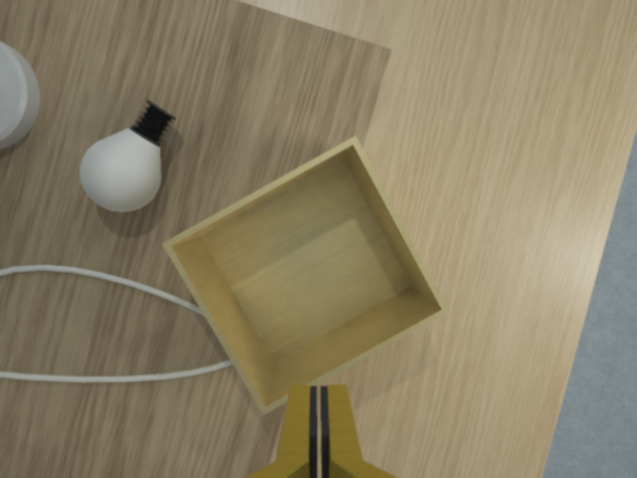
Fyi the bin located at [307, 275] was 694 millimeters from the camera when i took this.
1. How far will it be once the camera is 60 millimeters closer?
634 millimeters.
